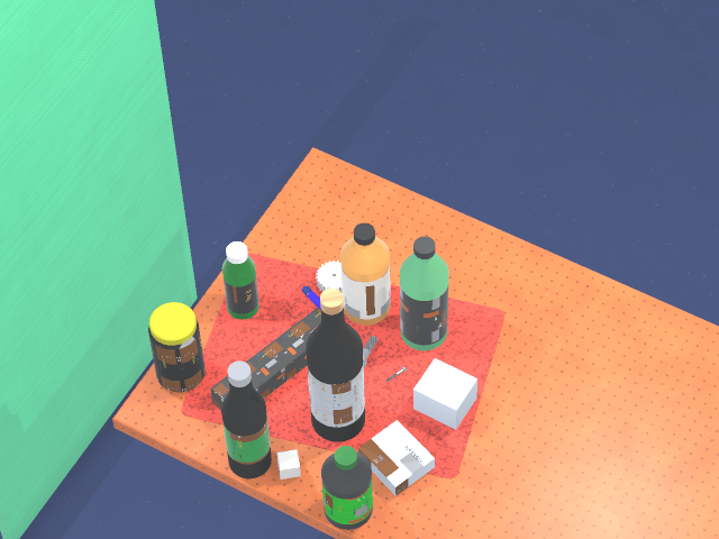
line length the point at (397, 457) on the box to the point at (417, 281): 24 cm
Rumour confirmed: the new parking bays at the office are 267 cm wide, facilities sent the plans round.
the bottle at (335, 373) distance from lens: 289 cm
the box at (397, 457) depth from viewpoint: 299 cm
